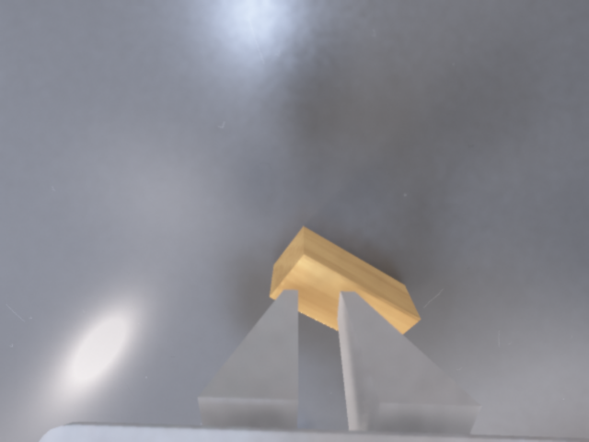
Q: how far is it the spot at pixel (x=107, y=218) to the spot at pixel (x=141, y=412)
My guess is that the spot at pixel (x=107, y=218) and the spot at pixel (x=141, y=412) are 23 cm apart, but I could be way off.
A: 17.3 cm
